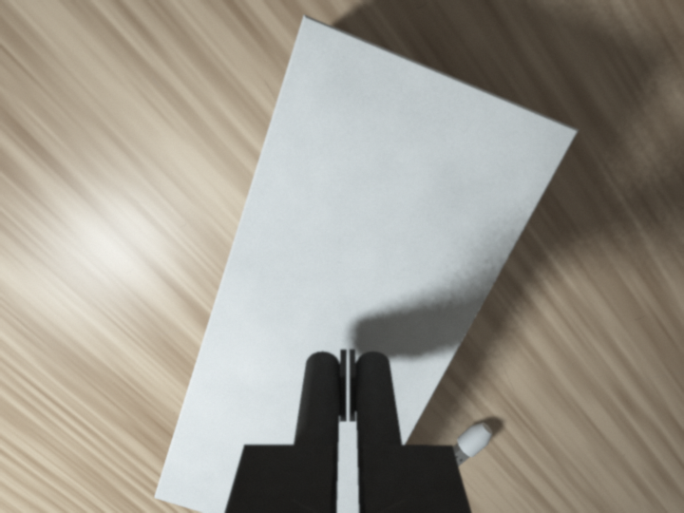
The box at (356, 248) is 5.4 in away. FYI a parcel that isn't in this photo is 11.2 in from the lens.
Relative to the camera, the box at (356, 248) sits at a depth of 5.4 in.
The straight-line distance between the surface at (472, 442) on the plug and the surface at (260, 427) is 4 in.
